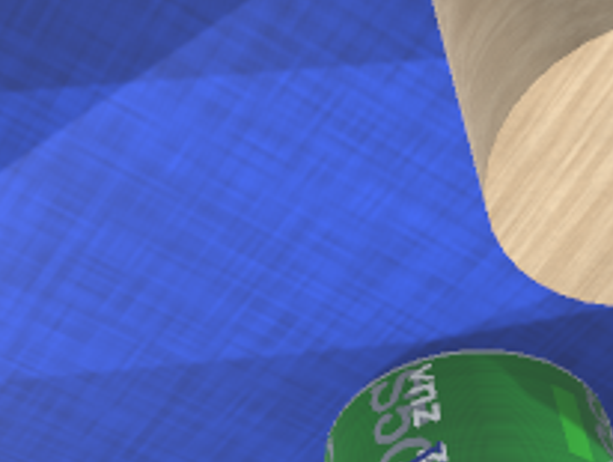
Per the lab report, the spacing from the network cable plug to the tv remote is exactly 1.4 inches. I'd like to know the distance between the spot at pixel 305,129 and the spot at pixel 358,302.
Just about 1.8 inches.
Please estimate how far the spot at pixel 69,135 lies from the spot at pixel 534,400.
Close to 4.3 inches.
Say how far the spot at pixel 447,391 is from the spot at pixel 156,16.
approx 3.9 inches
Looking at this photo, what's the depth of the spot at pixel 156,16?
Roughly 8.3 inches.
